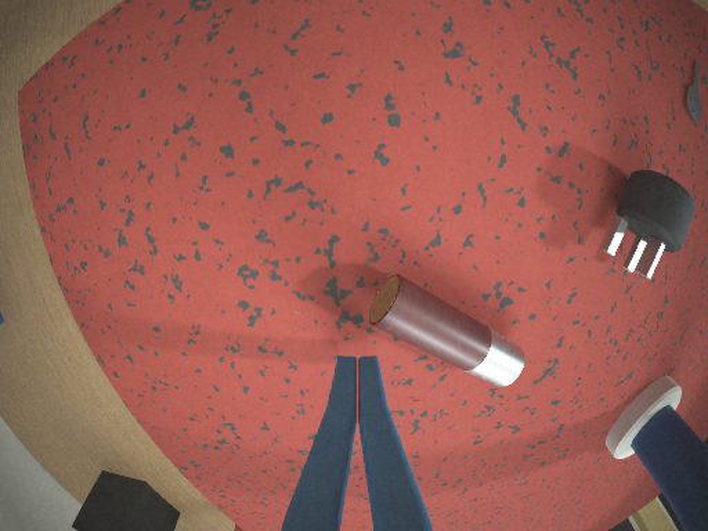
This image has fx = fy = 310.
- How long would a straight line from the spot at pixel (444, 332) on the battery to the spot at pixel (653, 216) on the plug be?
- 101mm
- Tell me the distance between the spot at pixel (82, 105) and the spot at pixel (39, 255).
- 1482mm
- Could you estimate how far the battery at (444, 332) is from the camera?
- 104mm
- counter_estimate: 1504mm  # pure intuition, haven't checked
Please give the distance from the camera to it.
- 104mm
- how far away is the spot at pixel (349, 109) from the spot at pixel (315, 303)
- 75mm
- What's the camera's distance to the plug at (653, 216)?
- 80mm
